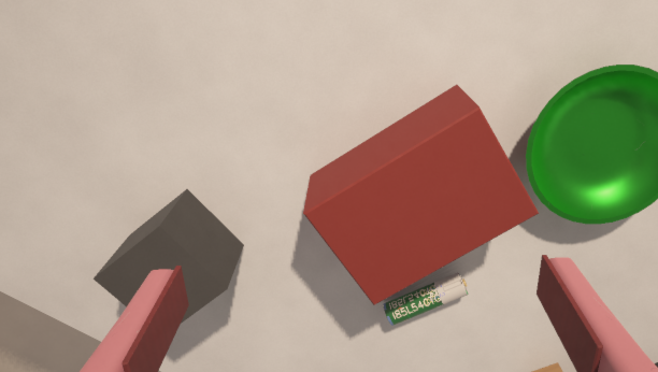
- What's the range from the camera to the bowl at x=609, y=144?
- Roughly 26.9 centimeters.
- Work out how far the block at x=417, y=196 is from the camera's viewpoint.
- Around 23.4 centimeters.
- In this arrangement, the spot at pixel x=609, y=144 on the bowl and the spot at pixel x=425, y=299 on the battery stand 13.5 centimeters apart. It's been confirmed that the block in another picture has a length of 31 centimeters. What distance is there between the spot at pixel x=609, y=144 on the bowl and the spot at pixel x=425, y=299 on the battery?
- No need to estimate: it's 13.5 centimeters.
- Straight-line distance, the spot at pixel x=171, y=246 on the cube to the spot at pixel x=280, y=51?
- Straight line: 10.9 centimeters.
